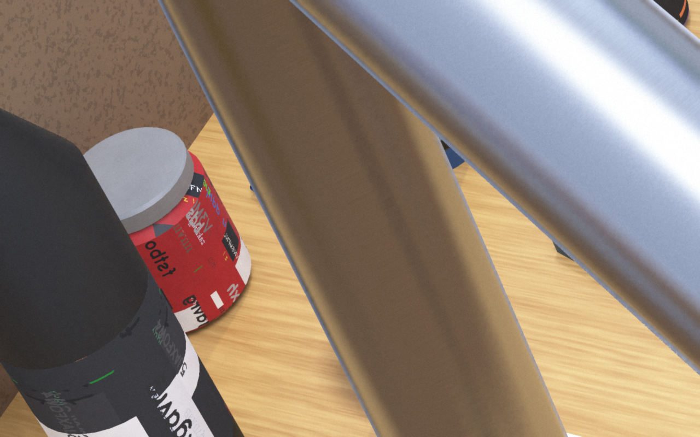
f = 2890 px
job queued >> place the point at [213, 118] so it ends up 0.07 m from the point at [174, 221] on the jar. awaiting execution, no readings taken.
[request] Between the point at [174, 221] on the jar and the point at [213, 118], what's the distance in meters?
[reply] 0.2 m.
